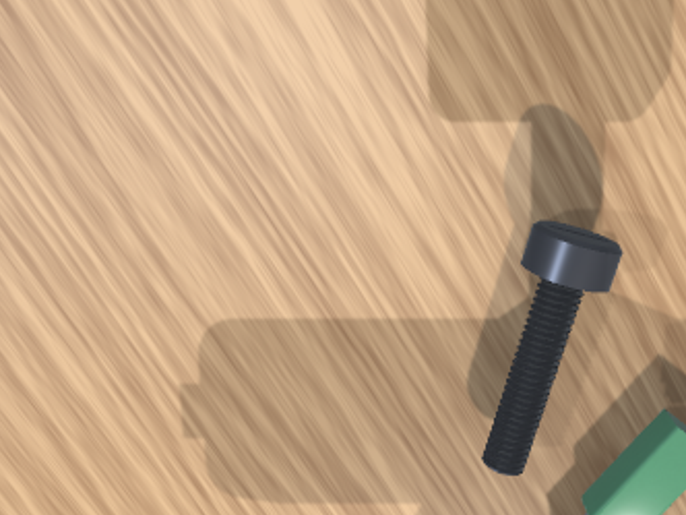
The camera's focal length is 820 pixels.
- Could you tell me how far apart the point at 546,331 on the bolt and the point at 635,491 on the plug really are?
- 0.045 m
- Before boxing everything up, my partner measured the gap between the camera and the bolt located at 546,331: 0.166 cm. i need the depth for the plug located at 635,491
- 0.176 m
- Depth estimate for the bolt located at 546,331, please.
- I think there's been a mix-up: it looks like 0.166 m, not 0.166 cm.
